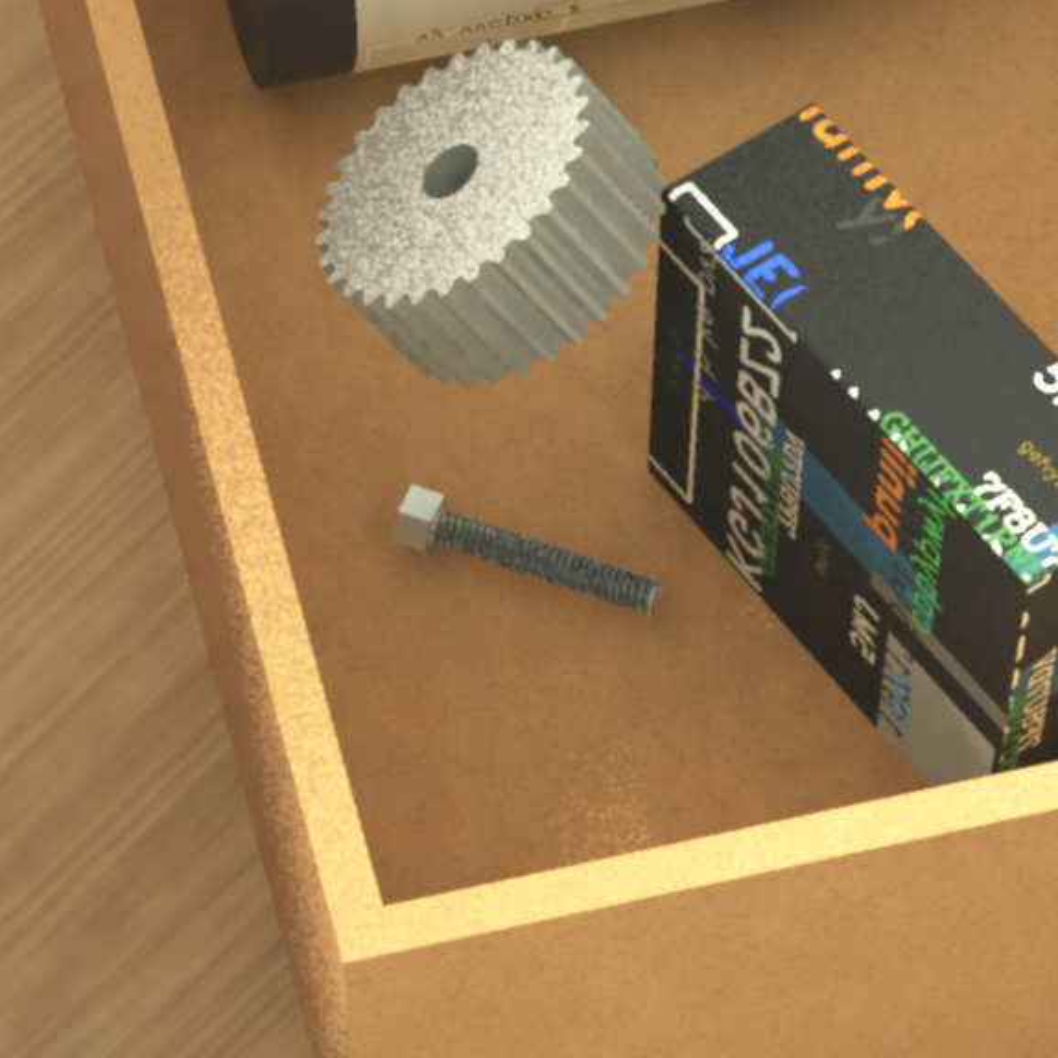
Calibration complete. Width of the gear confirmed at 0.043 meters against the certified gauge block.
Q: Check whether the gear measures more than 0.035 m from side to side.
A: yes
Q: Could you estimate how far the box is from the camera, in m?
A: 0.649
